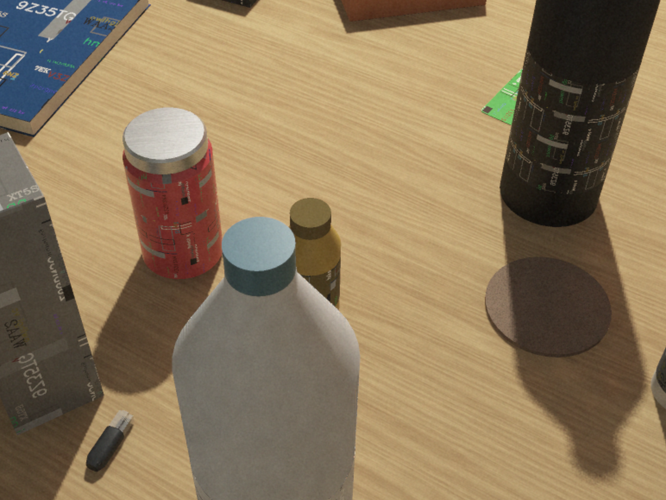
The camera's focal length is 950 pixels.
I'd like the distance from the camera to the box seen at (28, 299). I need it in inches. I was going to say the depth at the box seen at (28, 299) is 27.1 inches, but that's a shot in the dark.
23.4 inches.
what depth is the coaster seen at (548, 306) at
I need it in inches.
29.8 inches.
